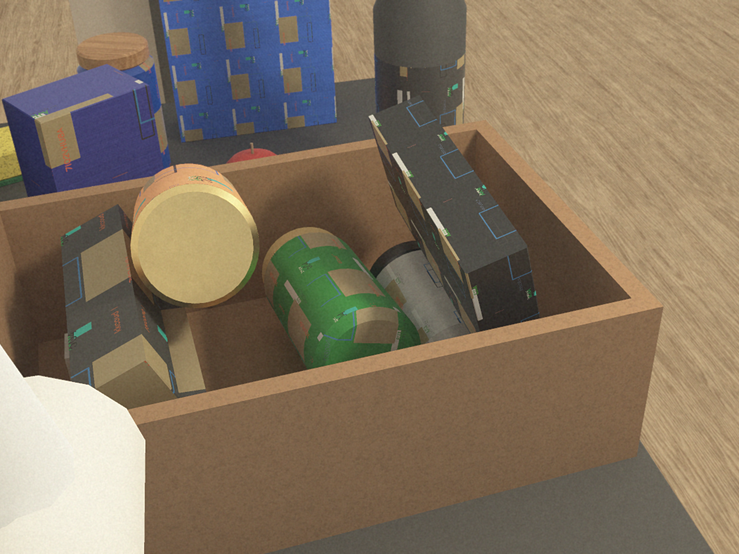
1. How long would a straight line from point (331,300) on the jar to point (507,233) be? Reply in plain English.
Measured in 3D, the distance from point (331,300) on the jar to point (507,233) is 124 millimetres.
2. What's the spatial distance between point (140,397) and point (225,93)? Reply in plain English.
The 3D distance between point (140,397) and point (225,93) comes to 529 millimetres.
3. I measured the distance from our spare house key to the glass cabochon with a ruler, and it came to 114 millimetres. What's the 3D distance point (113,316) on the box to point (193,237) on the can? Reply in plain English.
The 3D distance between point (113,316) on the box and point (193,237) on the can comes to 64 millimetres.
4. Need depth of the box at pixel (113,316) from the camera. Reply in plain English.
Measured from the camera, the box at pixel (113,316) is 551 millimetres away.
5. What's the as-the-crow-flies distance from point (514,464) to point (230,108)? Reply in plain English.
Straight-line distance, point (514,464) to point (230,108): 553 millimetres.
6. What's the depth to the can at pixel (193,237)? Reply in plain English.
The can at pixel (193,237) is at a depth of 552 millimetres.
